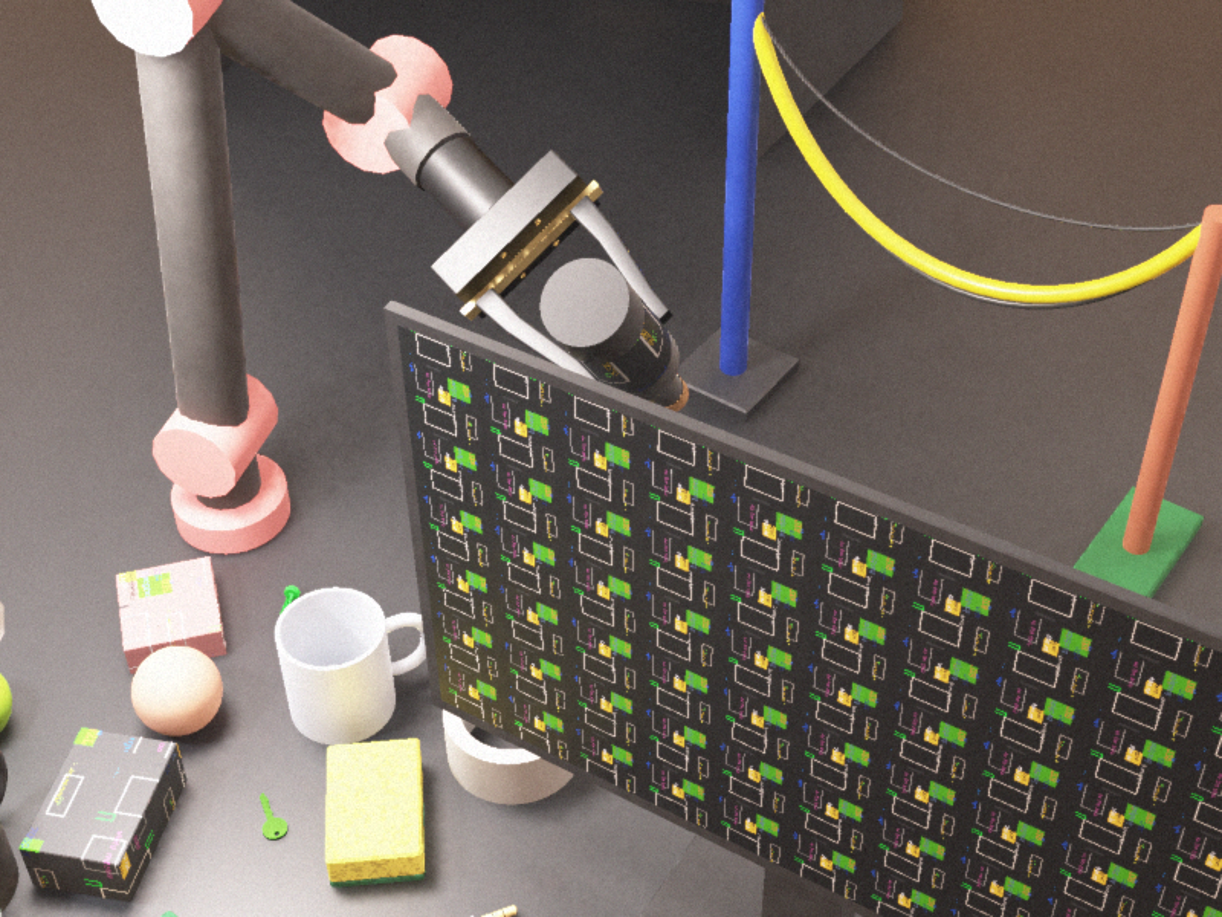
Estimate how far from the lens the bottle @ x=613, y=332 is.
about 1.2 m
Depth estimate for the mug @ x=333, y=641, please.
about 1.44 m
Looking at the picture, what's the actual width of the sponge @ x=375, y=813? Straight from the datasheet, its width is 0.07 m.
0.07 m
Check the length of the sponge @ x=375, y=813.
about 0.11 m
